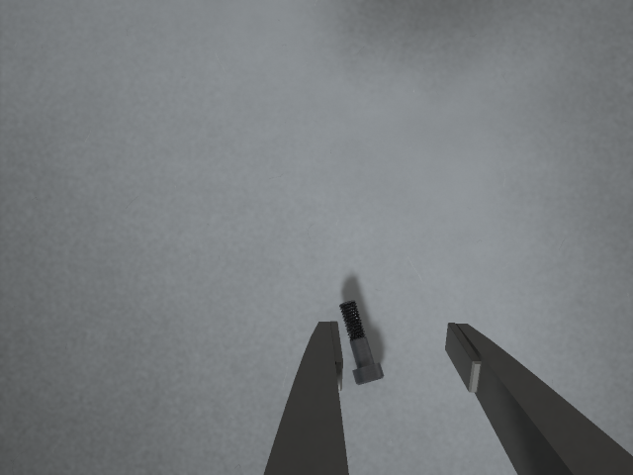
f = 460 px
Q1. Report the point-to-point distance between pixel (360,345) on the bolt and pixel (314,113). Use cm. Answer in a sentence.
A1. In the real scene, pixel (360,345) on the bolt and pixel (314,113) are separated by 15.4cm, point to point.

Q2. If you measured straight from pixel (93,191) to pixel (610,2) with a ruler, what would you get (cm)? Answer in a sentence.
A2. The direct distance between pixel (93,191) and pixel (610,2) works out to 41.2cm.

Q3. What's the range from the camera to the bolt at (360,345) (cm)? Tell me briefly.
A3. The bolt at (360,345) sits 24.4cm from the camera.

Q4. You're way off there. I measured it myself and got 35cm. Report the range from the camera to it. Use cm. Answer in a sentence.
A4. Relative to the camera, the bolt at (360,345) sits at a depth of 35cm.

